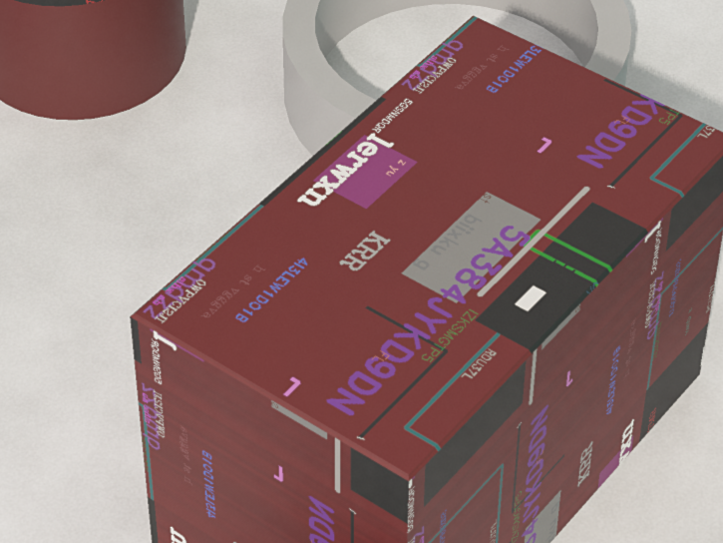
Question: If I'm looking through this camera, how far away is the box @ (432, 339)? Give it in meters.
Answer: 0.46m

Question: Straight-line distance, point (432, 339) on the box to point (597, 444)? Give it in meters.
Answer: 0.07m

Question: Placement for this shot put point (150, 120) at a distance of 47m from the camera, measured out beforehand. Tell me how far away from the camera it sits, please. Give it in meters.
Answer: Roughly 0.63m. The 47m figure must have the wrong number or unit.

